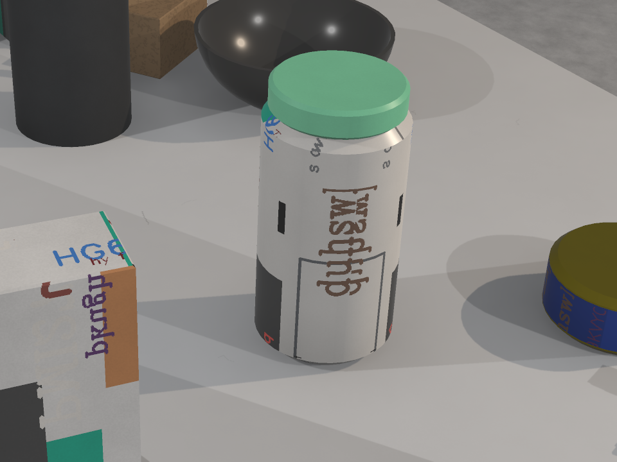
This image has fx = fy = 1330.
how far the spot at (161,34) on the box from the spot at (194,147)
108 millimetres

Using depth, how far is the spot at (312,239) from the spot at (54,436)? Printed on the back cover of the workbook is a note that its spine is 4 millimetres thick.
193 millimetres

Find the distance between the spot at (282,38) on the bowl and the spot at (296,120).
369 millimetres

